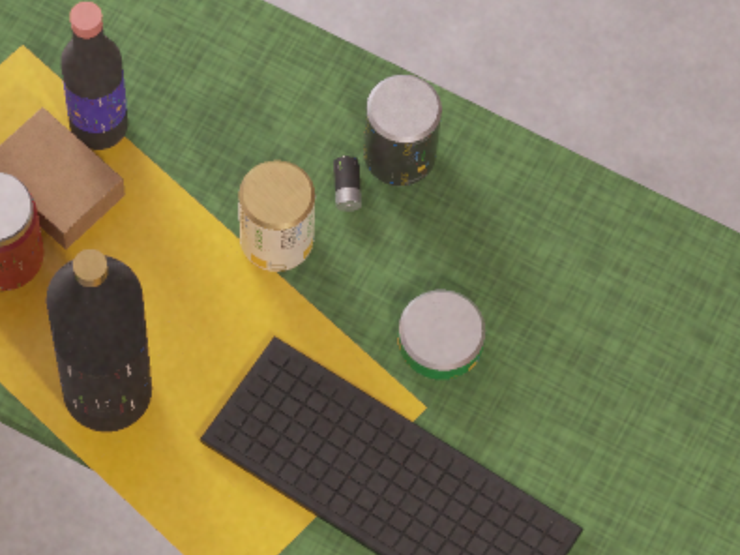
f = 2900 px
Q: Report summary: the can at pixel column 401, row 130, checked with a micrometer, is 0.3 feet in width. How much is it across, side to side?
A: 0.3 feet
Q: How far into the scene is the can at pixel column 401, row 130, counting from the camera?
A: 11.9 feet
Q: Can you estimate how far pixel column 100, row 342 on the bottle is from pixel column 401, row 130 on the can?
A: 1.7 feet
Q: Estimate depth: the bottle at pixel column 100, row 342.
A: 11 feet
